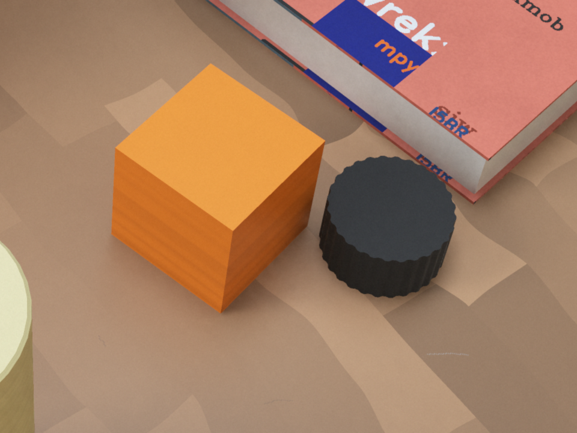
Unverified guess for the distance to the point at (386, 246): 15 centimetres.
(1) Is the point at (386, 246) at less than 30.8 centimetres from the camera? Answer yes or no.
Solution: No
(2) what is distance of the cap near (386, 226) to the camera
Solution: 39.2 centimetres
